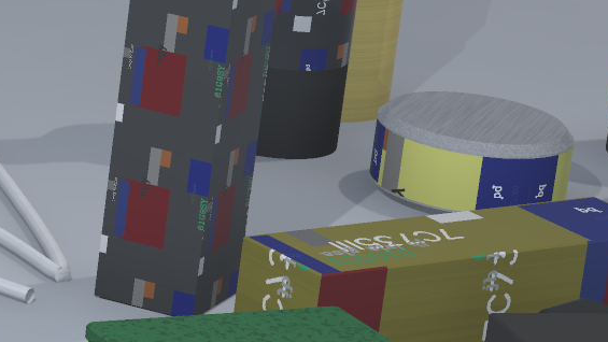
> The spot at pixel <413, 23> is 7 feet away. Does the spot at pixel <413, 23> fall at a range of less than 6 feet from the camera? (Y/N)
N
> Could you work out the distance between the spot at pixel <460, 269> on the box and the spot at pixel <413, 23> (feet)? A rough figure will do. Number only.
2
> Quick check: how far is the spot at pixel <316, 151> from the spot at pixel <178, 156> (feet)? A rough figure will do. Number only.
1
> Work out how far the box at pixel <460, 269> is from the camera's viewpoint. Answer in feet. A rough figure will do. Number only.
5
